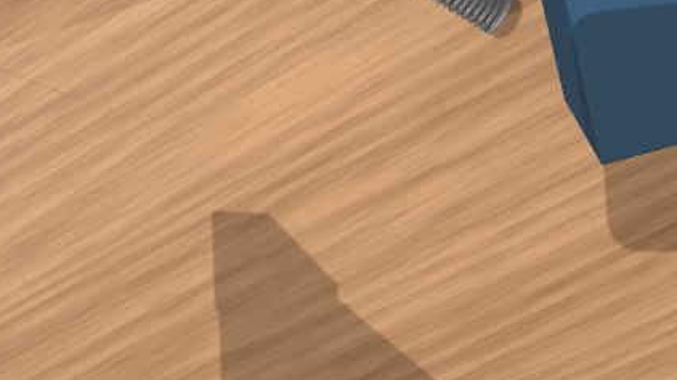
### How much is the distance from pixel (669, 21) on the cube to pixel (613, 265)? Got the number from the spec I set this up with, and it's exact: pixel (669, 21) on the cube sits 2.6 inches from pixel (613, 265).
2.6 inches

